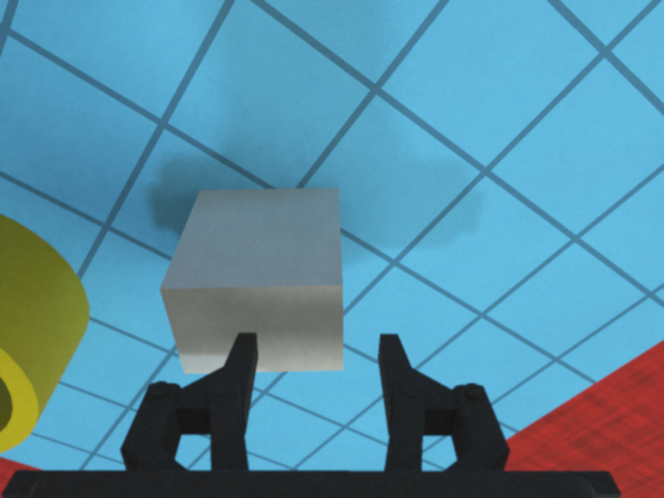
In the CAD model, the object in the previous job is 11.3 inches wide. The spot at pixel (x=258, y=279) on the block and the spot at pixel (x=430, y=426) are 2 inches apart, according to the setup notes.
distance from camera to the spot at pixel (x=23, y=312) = 5.8 inches.
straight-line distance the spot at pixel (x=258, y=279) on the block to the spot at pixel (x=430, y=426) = 2 inches.
